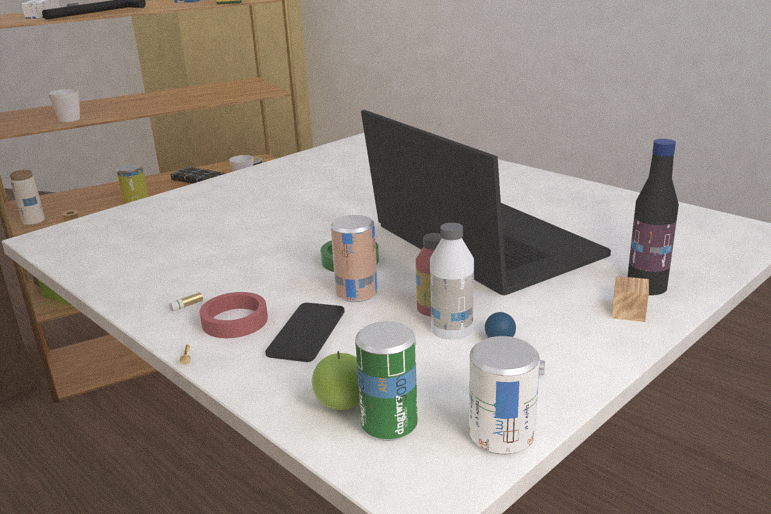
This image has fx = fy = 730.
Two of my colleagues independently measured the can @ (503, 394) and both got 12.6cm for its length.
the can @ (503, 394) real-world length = 12.6cm
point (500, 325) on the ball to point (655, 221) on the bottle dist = 28.7cm
